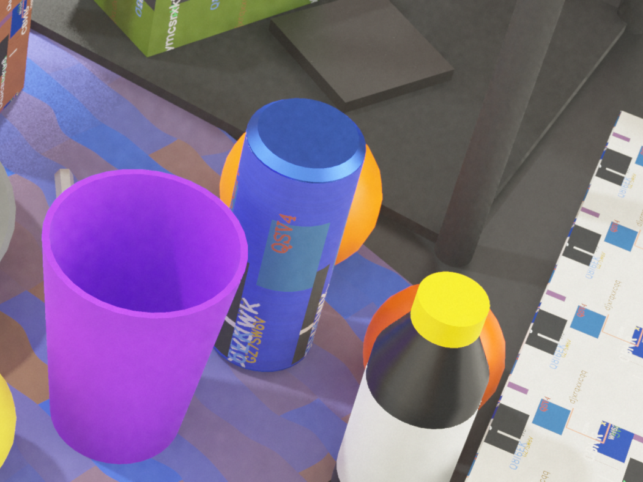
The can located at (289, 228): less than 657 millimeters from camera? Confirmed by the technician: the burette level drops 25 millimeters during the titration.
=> No
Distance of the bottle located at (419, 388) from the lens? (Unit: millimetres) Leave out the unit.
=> 754
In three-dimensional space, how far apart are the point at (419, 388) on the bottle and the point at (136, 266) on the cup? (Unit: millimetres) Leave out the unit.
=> 149
